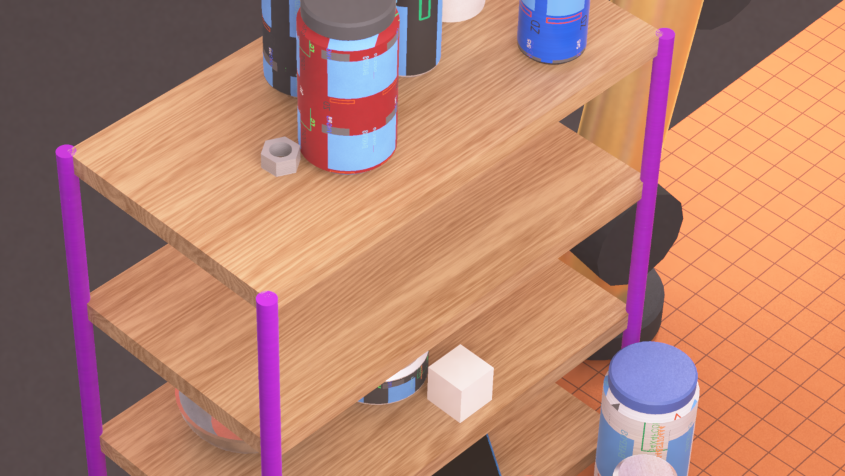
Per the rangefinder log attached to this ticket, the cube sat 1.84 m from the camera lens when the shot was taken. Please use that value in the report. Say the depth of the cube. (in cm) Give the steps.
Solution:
Distance from the camera = 184.0 cm, as given
Answer: 184.0 cm
